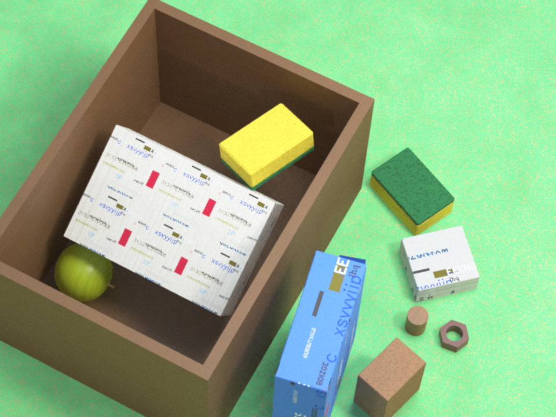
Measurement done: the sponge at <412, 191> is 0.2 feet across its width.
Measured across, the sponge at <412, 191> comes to 0.2 feet.
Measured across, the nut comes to 0.1 feet.
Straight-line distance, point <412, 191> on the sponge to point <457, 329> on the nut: 0.5 feet.
